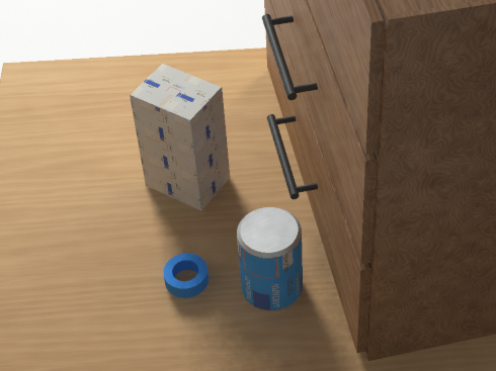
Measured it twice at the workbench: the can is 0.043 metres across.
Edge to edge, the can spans 0.043 metres.
